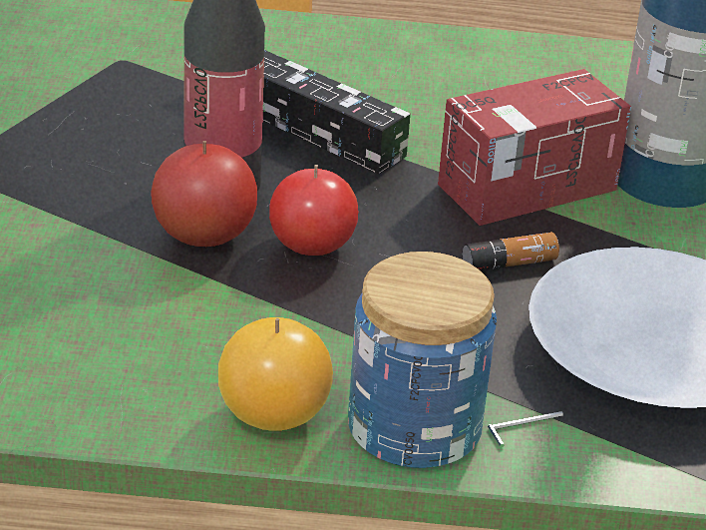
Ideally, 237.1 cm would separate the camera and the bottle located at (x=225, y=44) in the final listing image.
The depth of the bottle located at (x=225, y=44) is 119.7 cm.
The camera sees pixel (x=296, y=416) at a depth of 103.6 cm.
